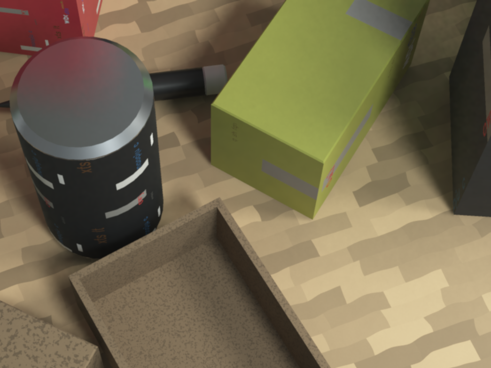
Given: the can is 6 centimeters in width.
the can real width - 6 centimeters.
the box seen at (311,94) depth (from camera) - 51 centimeters.
